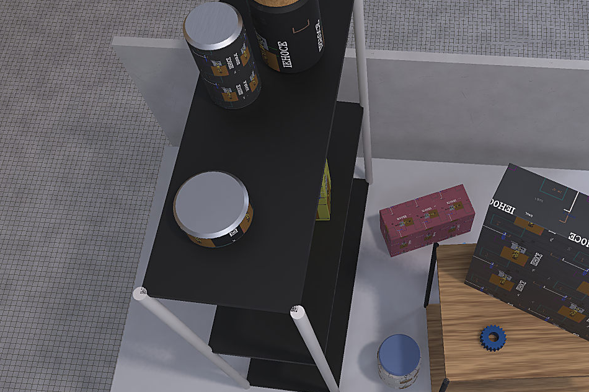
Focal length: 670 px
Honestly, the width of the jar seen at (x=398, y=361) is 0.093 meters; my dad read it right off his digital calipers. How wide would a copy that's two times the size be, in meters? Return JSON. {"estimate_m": 0.186}
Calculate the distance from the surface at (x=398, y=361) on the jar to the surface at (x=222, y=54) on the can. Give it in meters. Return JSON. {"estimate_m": 0.789}
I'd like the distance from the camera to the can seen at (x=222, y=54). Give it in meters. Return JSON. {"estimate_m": 0.905}
